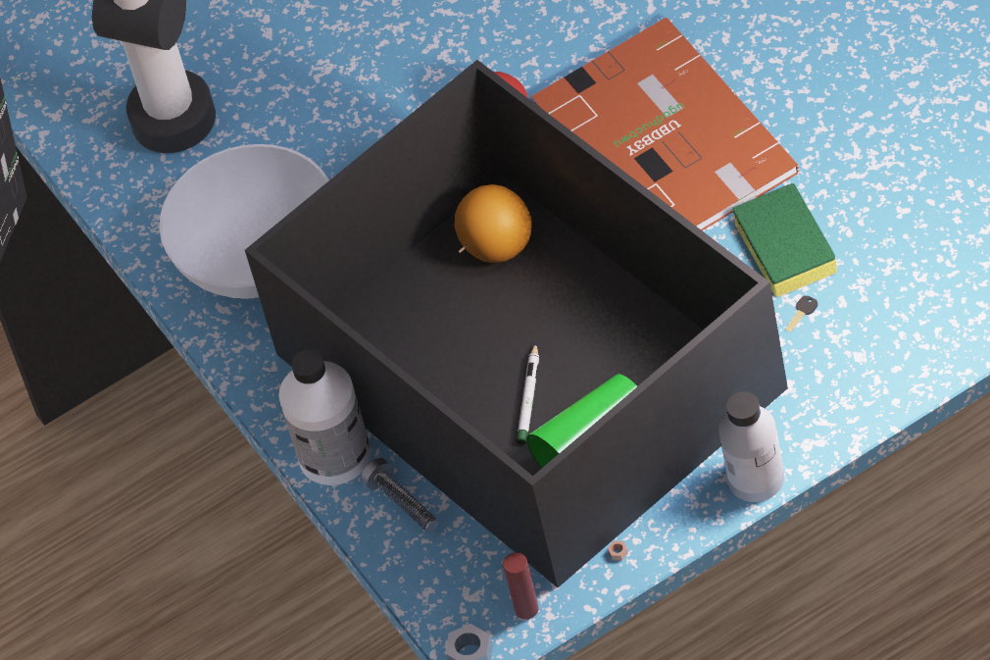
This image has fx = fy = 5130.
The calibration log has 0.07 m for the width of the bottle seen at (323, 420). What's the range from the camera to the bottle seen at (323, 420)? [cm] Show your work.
Real size ≈ 7.0 cm, as given
Endpoints: (288, 427), (358, 406)
Size in the image = √((358 − 288)² + (427 − 406)²) = 73 px
Depth = focal length × real size ÷ size in the image = 5130 × 7.0 ÷ 73 = 491.9 cm
